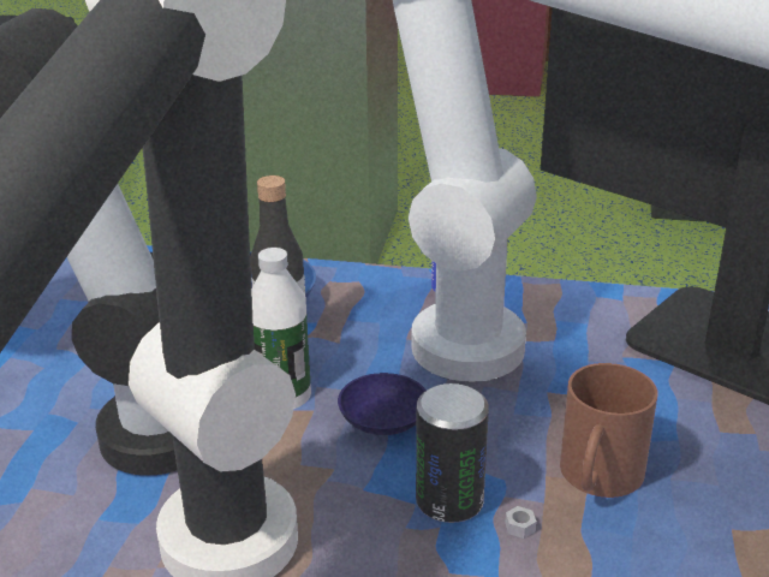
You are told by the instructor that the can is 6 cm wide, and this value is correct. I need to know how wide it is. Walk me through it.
Real size = 6.0 cm (as stated)
No estimate is needed, so the answer is 6.0 cm.
